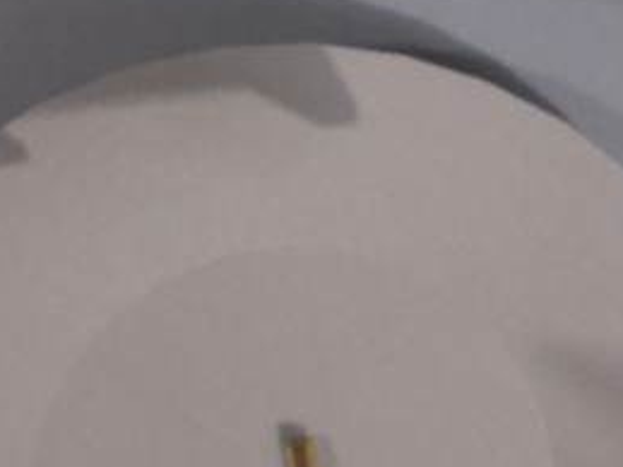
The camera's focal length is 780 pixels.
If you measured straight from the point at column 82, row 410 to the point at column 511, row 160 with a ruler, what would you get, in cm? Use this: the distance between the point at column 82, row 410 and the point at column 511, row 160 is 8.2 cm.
8.2
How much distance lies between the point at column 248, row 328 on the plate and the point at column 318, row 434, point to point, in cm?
2.2
